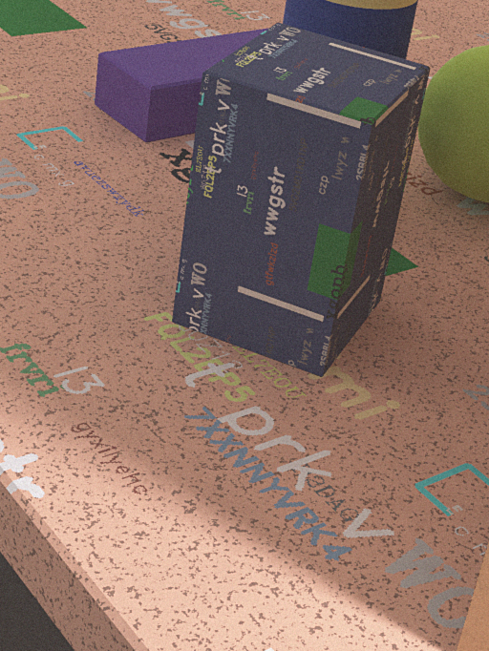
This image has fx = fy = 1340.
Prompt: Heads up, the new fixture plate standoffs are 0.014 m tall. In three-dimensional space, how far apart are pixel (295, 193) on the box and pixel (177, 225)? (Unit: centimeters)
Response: About 11.5 centimeters.

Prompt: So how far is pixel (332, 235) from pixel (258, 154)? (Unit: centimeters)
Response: About 3.6 centimeters.

